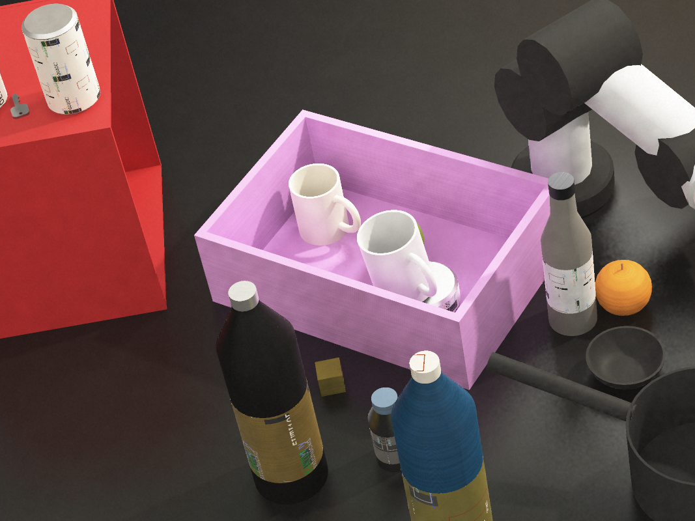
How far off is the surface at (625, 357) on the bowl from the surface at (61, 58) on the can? 0.76 m
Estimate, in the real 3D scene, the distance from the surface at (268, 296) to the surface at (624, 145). 0.54 m
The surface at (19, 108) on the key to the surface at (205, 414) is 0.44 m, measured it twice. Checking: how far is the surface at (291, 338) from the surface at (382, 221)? 0.33 m
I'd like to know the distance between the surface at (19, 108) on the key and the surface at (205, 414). 0.44 m
